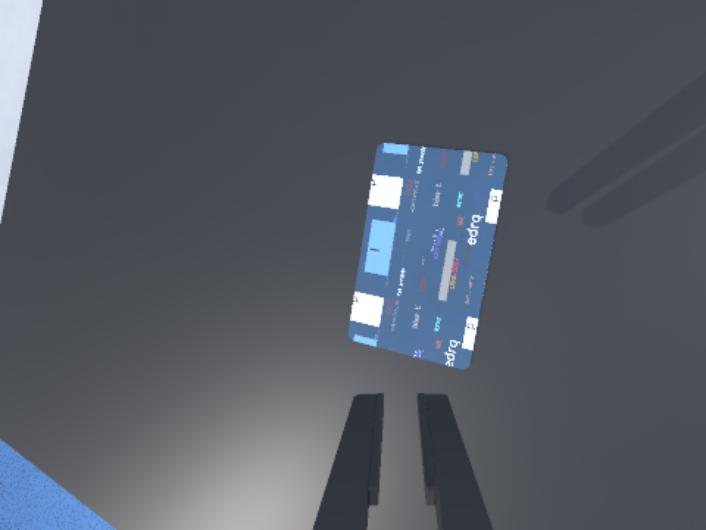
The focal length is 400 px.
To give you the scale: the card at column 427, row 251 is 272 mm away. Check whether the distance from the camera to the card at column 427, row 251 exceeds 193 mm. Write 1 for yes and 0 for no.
1
